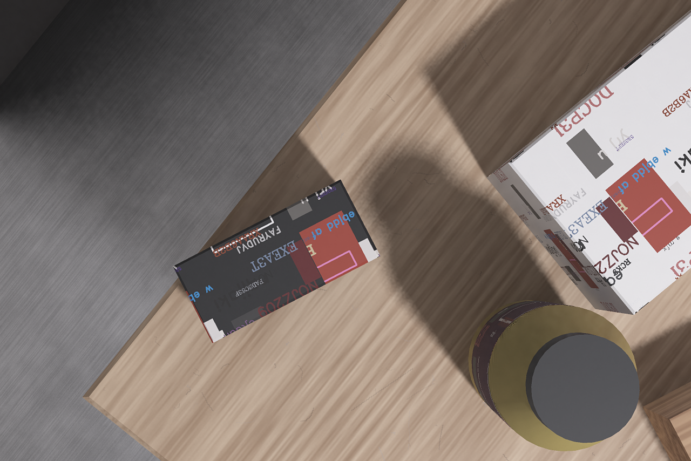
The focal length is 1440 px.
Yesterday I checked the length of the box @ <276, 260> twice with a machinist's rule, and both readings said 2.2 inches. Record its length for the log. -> 2.2 inches
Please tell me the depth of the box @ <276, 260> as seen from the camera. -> 16.8 inches
